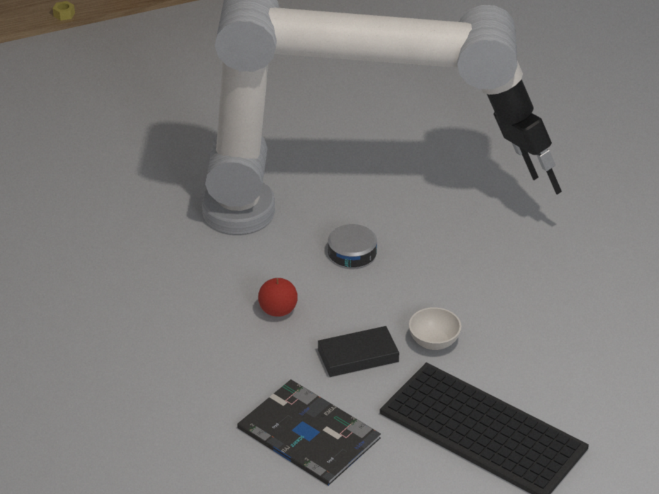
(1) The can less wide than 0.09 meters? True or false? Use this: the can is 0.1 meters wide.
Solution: false
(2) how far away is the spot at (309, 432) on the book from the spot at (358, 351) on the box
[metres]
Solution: The 3D distance between the spot at (358, 351) on the box and the spot at (309, 432) on the book comes to 0.22 meters.
